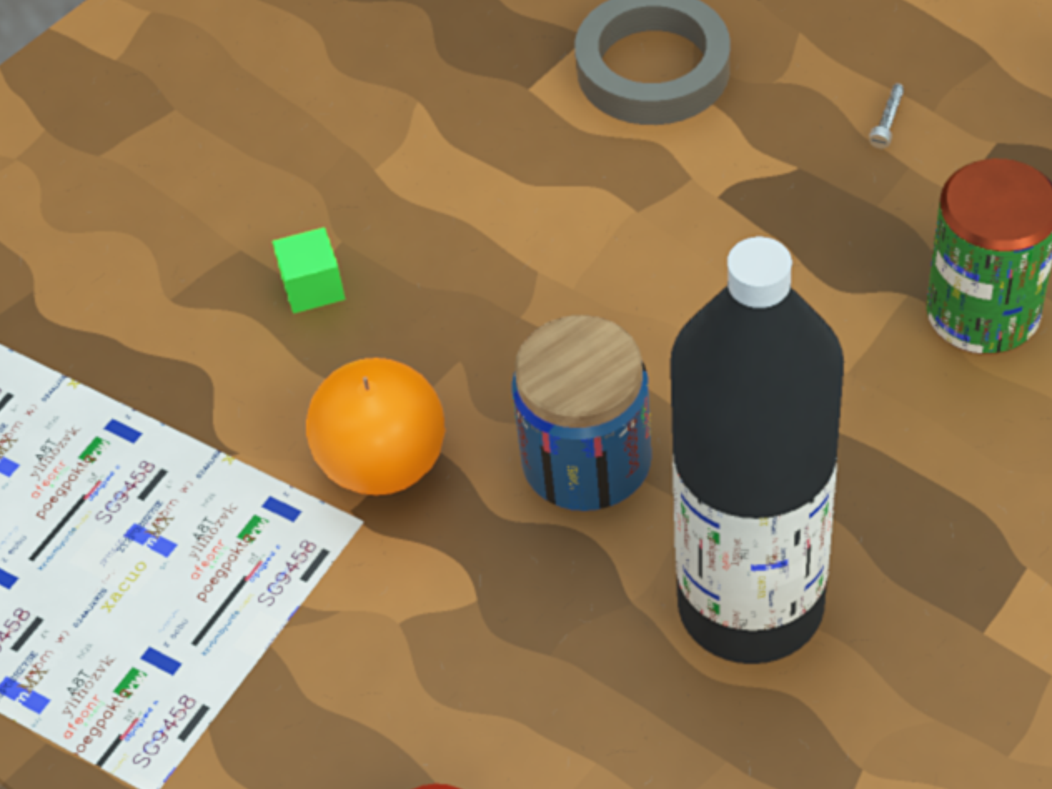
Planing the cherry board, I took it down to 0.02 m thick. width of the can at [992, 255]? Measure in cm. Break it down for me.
Depth ≈ 131.8 cm
Edge pixels: (934, 245), (1048, 267)
Apparent size = √((1048 - 934)² + (267 - 245)²) = 116 px
Focal length ≈ 2160 px
Actual size = depth · apparent size / focal length = 131.8 · 116 / 2160 = 7.1 cm
